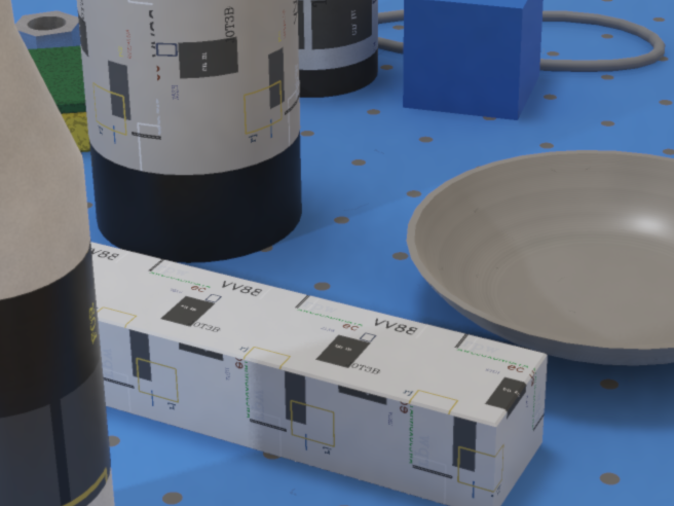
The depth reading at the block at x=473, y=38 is 78 cm.
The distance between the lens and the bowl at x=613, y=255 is 67 cm.
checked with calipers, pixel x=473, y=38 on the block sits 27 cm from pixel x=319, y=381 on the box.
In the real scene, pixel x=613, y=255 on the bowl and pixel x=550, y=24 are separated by 24.6 cm, point to point.
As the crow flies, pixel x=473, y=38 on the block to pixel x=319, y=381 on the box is 27 cm.
